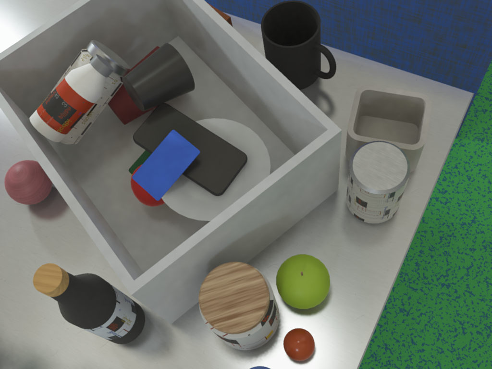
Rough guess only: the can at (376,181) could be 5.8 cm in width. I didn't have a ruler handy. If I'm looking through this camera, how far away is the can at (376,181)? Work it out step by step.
True size ≈ 7.0 cm
Opposite edges: (348, 174), (404, 189)
Apparent size = √((404 - 348)² + (189 - 174)²) = 58 px
Focal length ≈ 550 px
Depth = focal length · true size / apparent size = 550 · 7.0 / 58 = 66.4 cm
